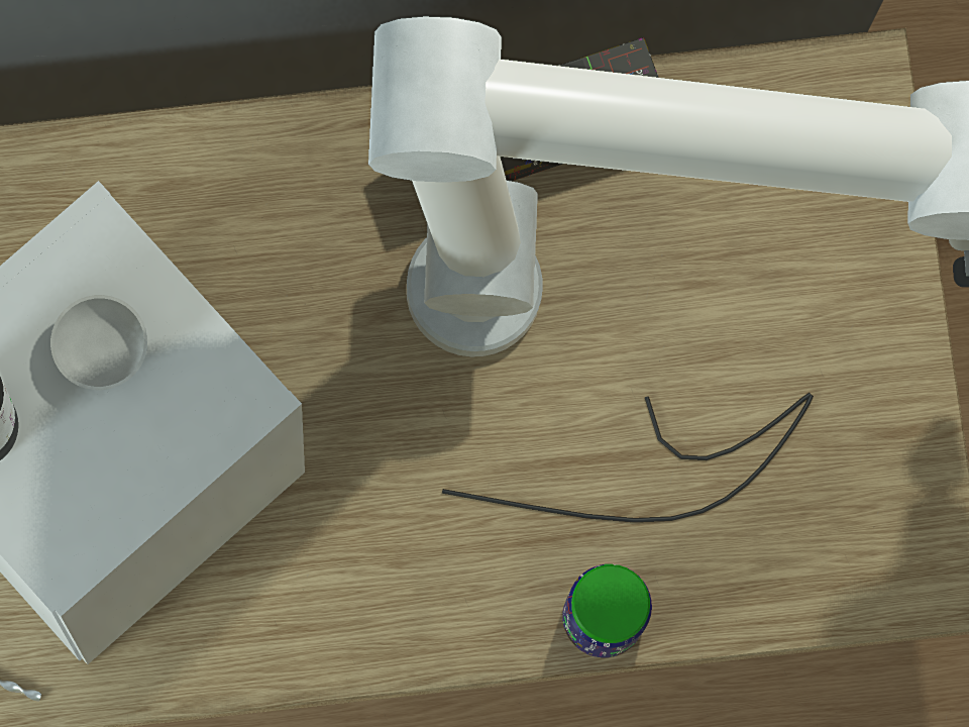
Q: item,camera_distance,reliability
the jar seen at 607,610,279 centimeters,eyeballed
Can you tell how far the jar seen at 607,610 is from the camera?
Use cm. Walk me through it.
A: Actual size ~ 7.7 cm
Opposite edges: (569, 592), (644, 629)
Apparent size = sqrt((644 - 569)**2 + (629 - 592)**2) = 84 px
Focal length ~ 3820 px
Depth = focal length * actual size / apparent size = 3820 * 7.7 / 84 = 350.2 cm
